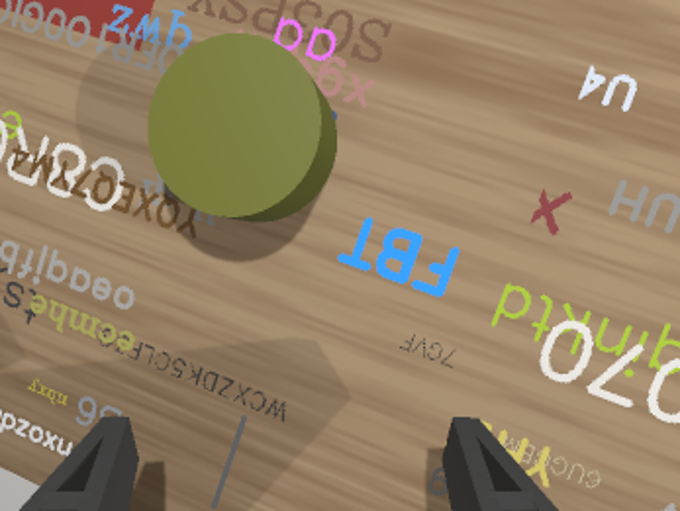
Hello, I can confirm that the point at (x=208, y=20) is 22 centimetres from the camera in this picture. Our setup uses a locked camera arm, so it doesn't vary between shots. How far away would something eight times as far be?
176 centimetres

